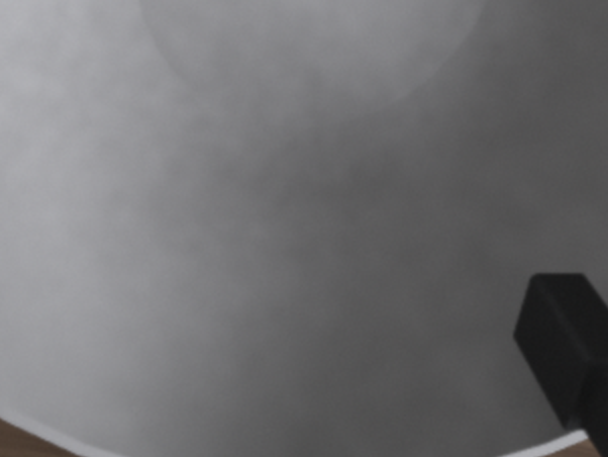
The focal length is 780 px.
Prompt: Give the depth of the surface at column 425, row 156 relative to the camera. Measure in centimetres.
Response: 17.3 cm.

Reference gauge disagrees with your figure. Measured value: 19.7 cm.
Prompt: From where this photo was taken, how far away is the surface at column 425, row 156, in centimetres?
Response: 19.7 cm.

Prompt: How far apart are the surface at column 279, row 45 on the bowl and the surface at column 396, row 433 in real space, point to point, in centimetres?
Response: 9 cm.

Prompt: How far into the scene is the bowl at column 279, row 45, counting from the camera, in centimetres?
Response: 17.7 cm.

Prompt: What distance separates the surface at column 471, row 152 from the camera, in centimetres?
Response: 19.5 cm.

